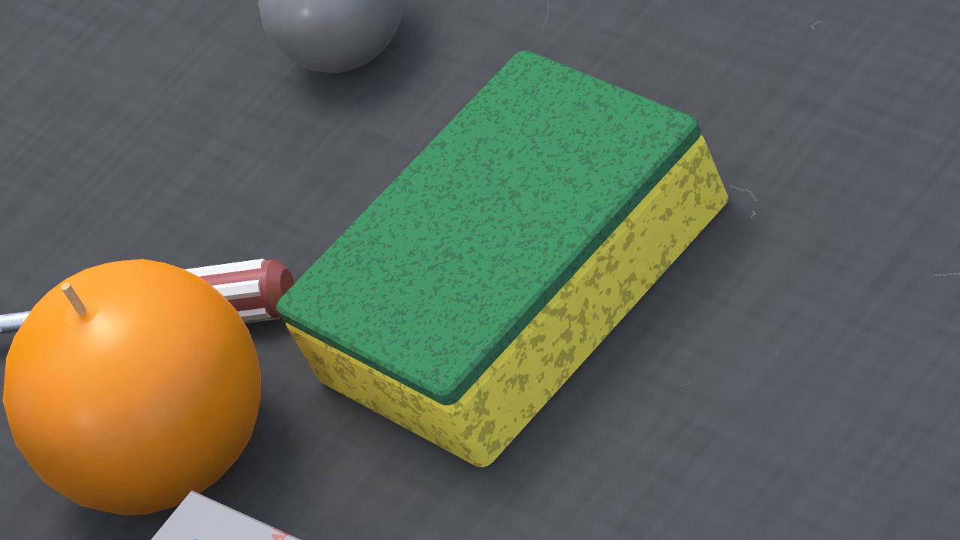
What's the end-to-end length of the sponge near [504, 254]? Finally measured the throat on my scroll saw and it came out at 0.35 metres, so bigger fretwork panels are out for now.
Roughly 0.111 metres at its longest.
